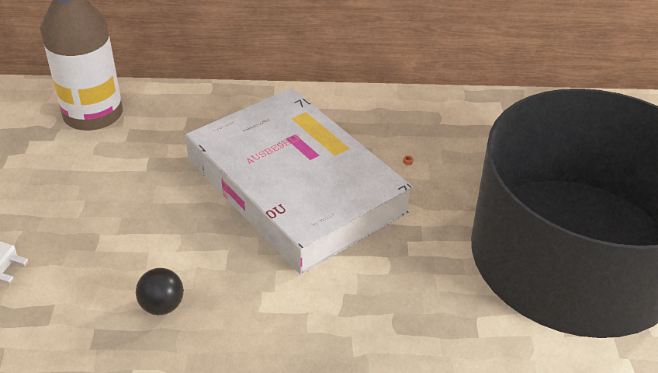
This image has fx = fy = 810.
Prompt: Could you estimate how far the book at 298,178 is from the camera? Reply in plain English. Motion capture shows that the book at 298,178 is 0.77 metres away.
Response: The book at 298,178 is at a depth of 0.77 metres.

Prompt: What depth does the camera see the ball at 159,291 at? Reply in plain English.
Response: The ball at 159,291 is at a depth of 0.665 metres.

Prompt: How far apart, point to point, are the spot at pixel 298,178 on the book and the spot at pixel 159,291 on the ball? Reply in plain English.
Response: A string stretched from the spot at pixel 298,178 on the book to the spot at pixel 159,291 on the ball would measure 0.179 metres.

